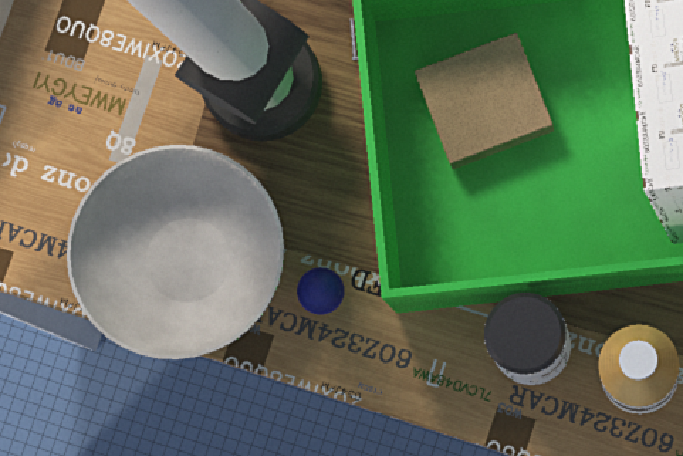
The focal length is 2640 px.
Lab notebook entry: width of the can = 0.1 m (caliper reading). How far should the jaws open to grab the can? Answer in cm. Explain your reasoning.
Physical size ~ 10.0 cm, as given
Answer: 10.0 cm
